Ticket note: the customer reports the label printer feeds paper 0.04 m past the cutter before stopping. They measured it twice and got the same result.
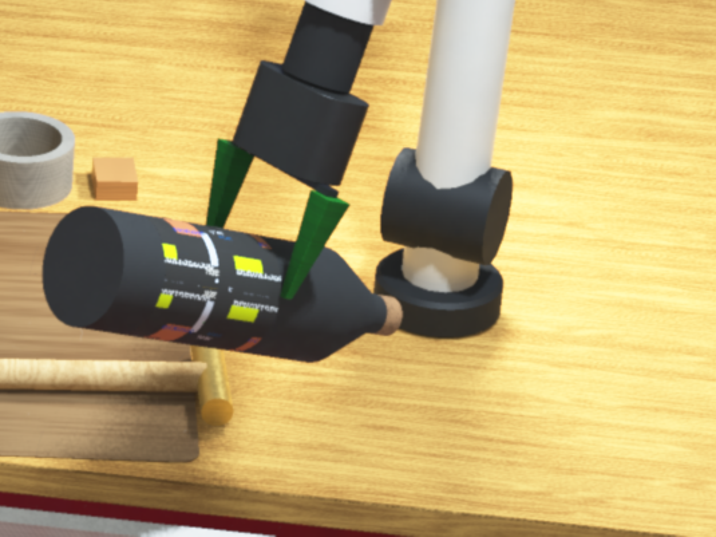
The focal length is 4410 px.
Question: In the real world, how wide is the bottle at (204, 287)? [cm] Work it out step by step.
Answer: Distance ~ 319.9 cm
Edge pixels: (212, 347), (231, 231)
Size in the image = sqrt((231 - 212)**2 + (347 - 231)**2) = 118 px
True size = distance * size in the image / focal length = 319.9 * 118 / 4410 = 8.6 cm
